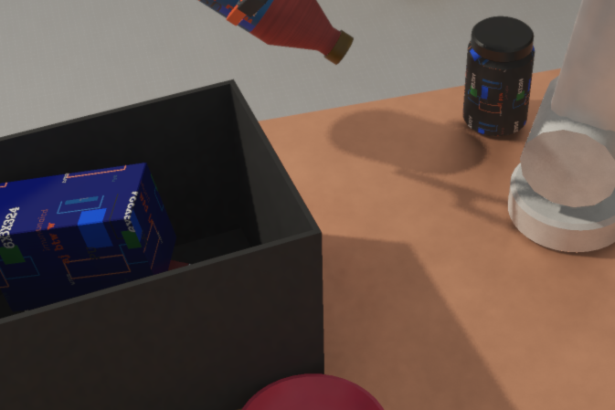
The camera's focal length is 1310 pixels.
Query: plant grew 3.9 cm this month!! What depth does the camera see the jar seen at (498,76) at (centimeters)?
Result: 123.6 cm or so.
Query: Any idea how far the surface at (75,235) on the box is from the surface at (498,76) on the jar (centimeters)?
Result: 45.9 cm
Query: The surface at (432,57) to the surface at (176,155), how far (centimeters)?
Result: Looks like 190.6 cm.
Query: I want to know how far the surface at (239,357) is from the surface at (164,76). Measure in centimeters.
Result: approx 197.6 cm
